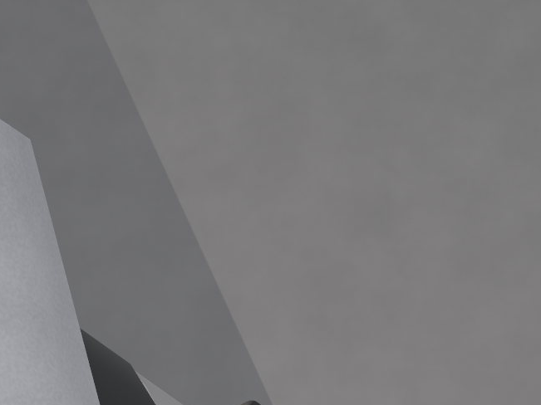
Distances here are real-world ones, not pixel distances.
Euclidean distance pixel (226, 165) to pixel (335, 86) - 0.12 metres
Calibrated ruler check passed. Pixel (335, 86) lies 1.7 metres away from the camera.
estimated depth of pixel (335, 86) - 1.7 metres
